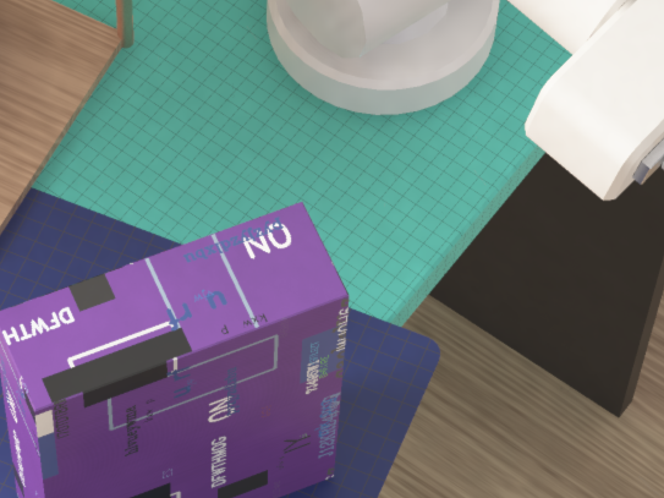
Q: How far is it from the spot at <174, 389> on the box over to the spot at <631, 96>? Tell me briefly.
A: Around 0.27 m, point to point.
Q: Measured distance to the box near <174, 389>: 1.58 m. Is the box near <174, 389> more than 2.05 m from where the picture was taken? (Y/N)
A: N
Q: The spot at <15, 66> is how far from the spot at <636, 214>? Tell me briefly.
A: 0.68 m
